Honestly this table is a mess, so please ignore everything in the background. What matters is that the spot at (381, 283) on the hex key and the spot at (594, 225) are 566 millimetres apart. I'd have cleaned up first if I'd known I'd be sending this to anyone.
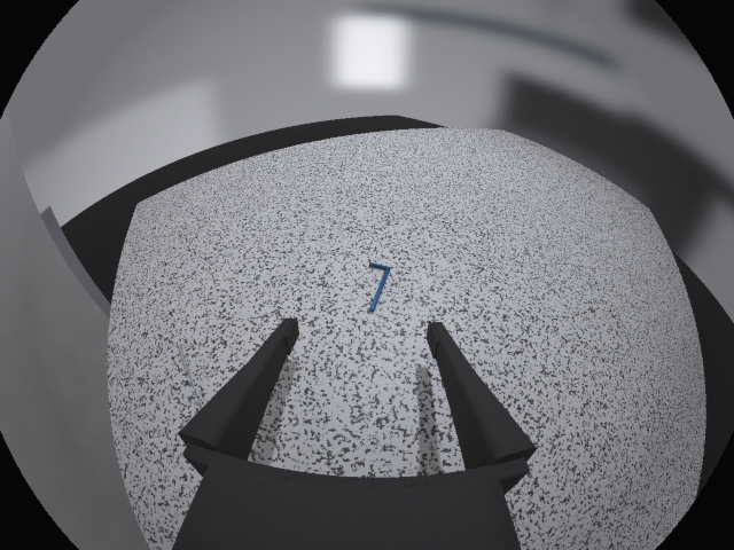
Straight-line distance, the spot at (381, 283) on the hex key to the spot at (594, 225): 566 millimetres.
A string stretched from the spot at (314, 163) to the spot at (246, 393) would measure 539 millimetres.
